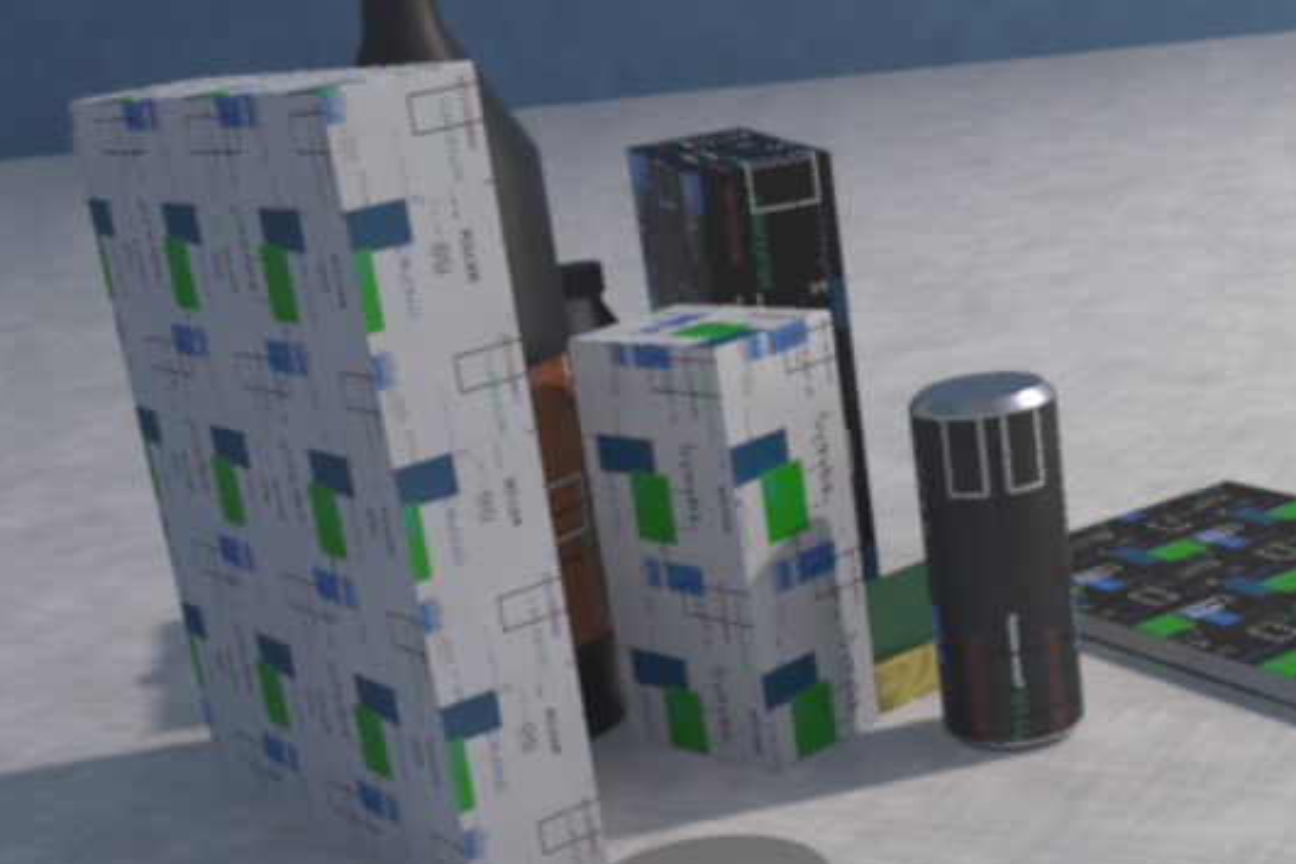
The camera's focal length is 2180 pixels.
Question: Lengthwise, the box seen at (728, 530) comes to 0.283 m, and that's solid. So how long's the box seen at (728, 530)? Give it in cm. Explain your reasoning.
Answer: Real span = 28.3 cm, as given
Answer: 28.3 cm
